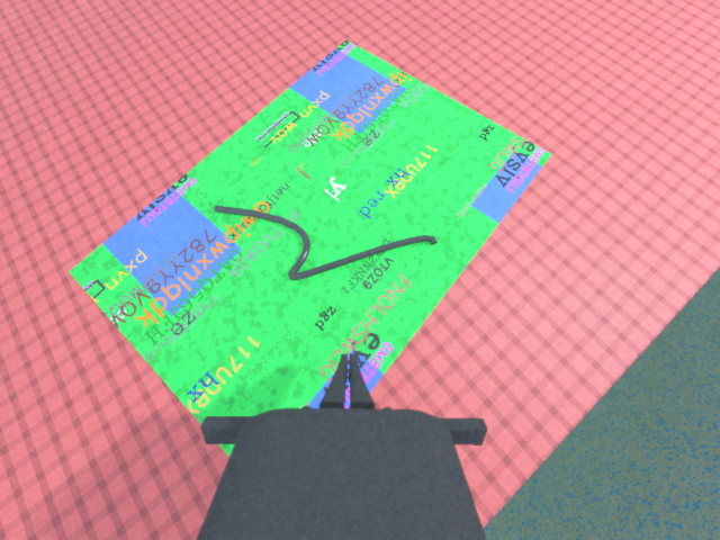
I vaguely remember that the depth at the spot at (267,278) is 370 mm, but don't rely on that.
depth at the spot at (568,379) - 199 mm
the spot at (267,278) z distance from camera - 228 mm
